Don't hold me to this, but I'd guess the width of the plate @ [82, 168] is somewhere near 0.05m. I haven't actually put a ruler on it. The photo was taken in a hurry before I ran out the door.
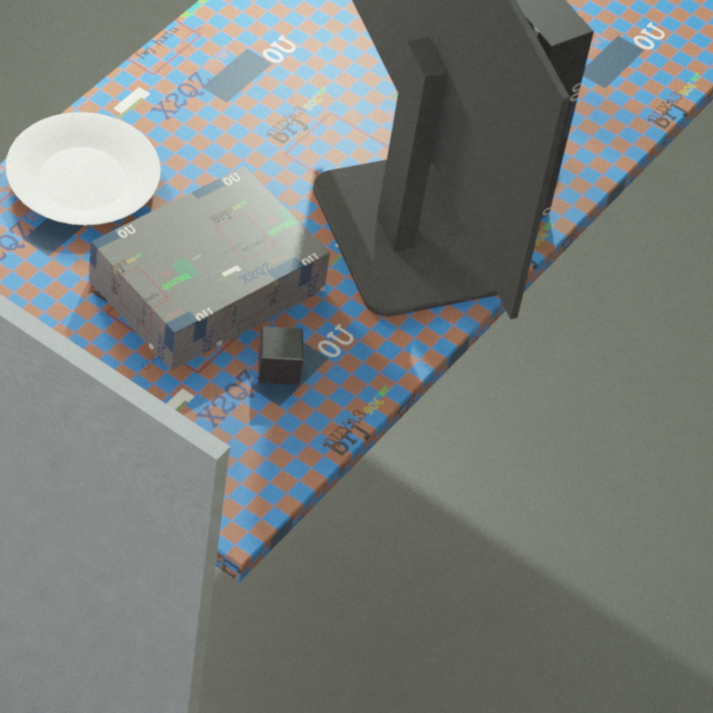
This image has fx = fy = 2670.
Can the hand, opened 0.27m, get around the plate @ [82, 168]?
Yes
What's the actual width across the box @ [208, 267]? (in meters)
0.22m
